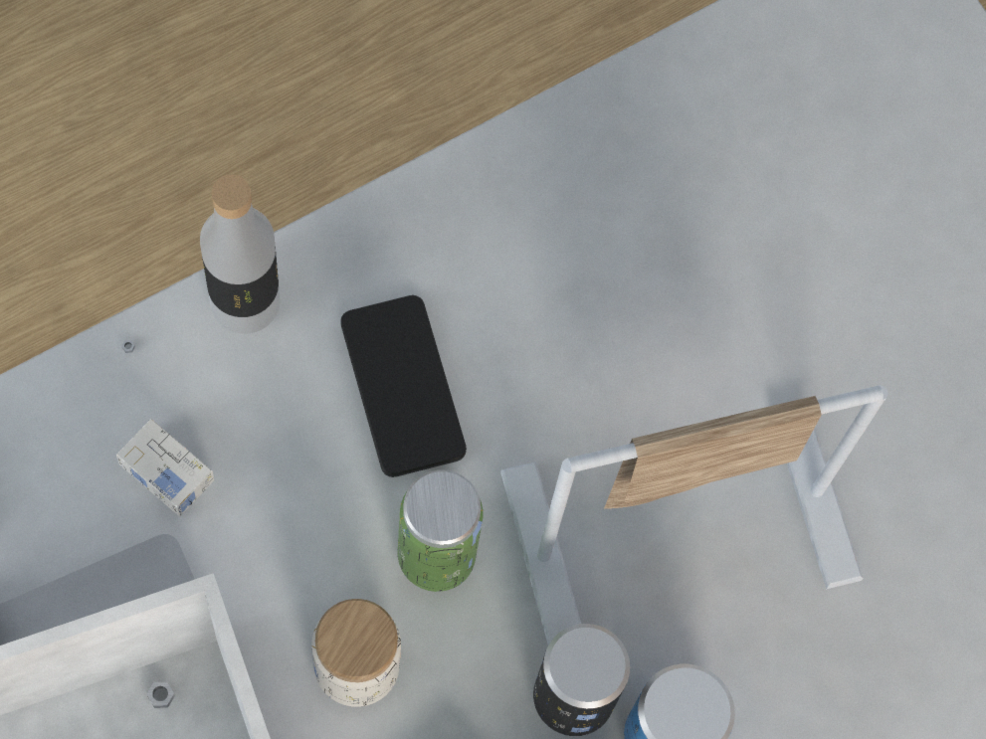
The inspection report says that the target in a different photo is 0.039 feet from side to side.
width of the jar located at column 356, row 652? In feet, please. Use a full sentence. The span of the jar located at column 356, row 652 from edge to edge is 0.2 feet.
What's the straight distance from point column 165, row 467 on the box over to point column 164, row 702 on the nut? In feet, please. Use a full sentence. A straight line from point column 165, row 467 on the box to point column 164, row 702 on the nut would be 0.6 feet long.
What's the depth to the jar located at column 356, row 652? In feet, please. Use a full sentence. The range from the camera to the jar located at column 356, row 652 is 6 feet.
